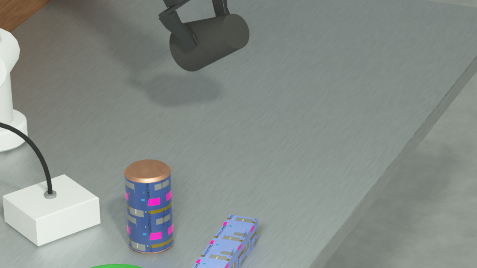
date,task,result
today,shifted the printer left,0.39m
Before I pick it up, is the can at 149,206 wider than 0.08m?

no

